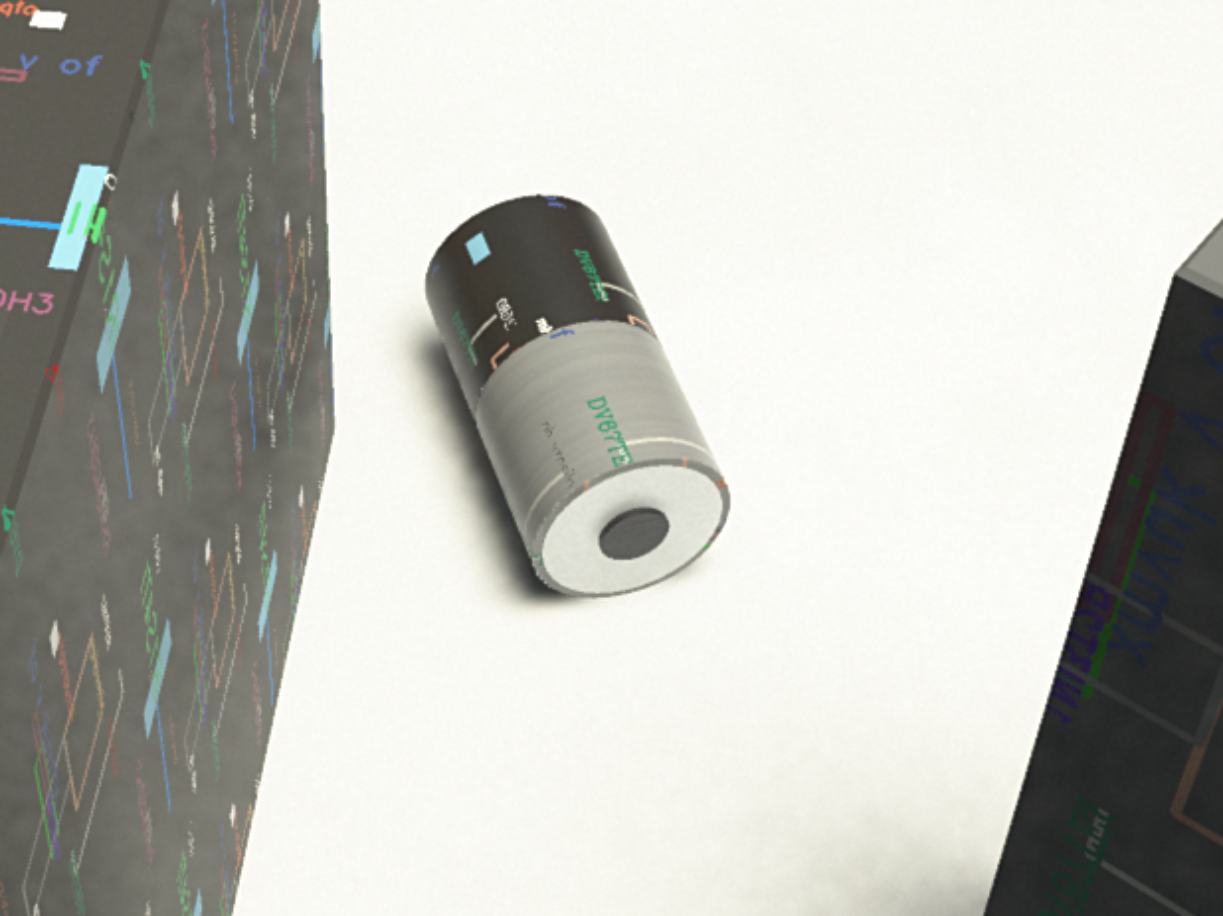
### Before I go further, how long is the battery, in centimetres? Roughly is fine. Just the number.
7

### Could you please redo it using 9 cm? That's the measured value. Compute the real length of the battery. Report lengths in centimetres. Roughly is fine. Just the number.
9

